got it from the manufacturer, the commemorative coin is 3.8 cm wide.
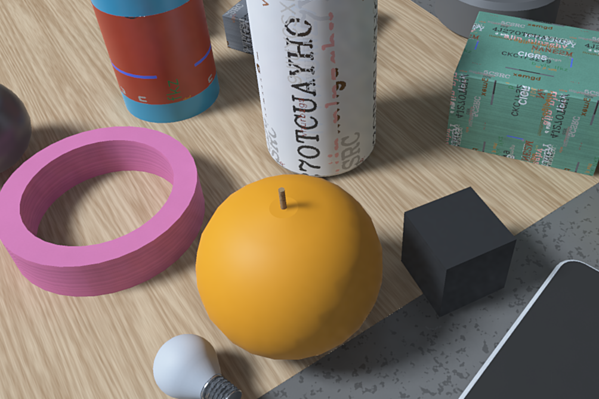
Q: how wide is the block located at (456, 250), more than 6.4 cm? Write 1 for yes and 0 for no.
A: 0
